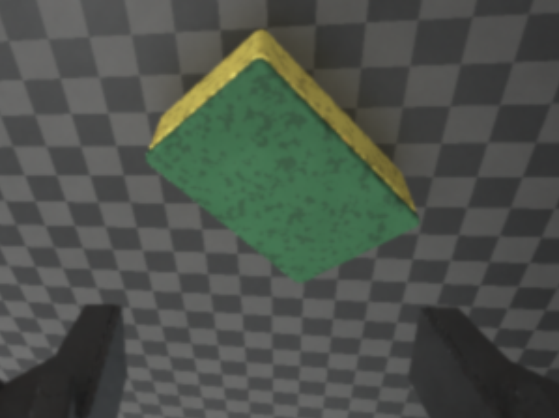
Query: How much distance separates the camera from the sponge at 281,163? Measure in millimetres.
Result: 183 millimetres
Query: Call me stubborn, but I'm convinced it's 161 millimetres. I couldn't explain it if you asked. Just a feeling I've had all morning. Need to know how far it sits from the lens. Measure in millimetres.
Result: 183 millimetres
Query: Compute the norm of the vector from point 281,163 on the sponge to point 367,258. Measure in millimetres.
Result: 112 millimetres
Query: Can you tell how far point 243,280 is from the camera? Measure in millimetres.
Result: 289 millimetres
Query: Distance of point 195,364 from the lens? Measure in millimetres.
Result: 358 millimetres
